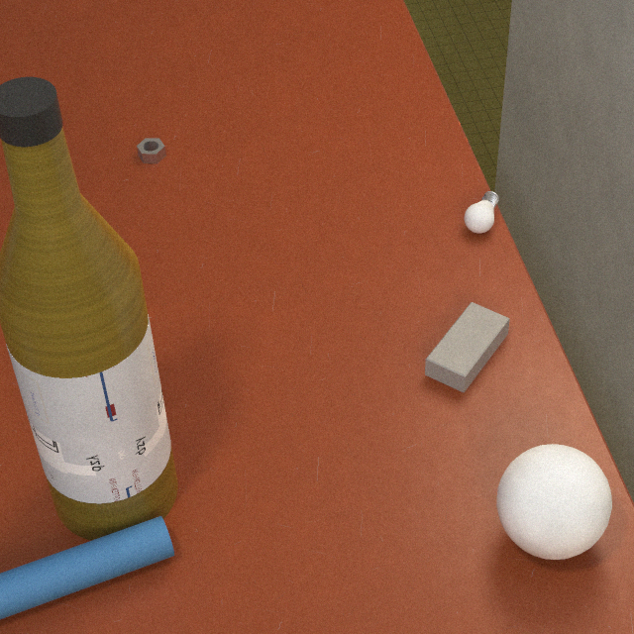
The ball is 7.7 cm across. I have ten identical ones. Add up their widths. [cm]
77 cm

